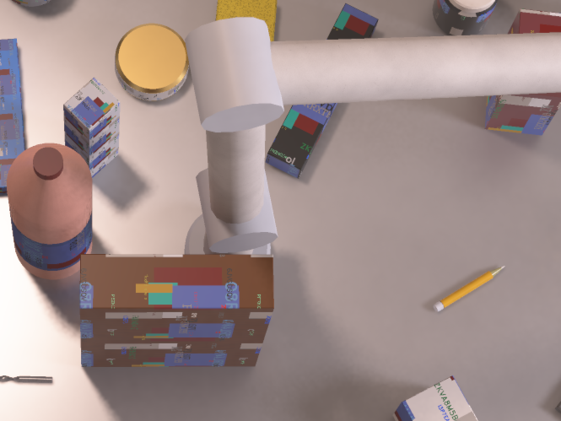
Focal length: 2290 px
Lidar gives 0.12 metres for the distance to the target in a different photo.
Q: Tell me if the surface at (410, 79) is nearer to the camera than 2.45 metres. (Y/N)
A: Y
